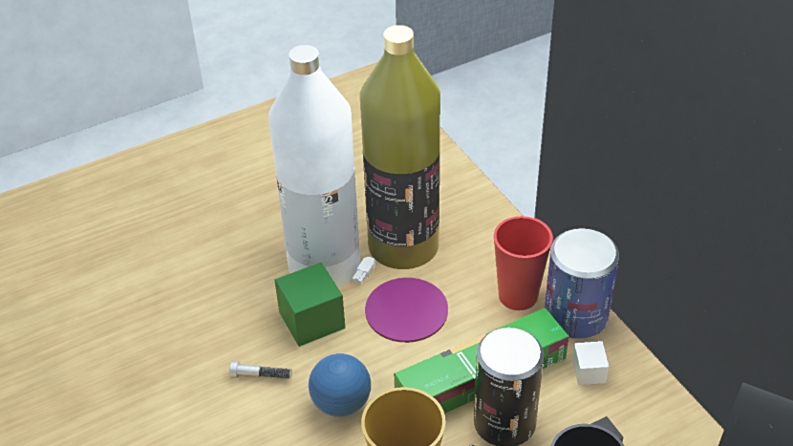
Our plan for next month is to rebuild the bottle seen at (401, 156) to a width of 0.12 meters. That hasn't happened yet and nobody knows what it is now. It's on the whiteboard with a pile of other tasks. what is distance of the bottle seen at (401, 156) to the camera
It's about 1.21 meters away.

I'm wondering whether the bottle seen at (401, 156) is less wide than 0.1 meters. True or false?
true

